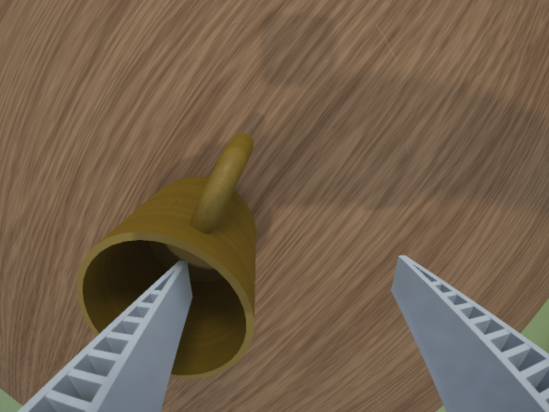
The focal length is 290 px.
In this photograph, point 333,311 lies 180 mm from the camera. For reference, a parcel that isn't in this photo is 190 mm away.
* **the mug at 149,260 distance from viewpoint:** 149 mm
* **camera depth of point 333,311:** 180 mm
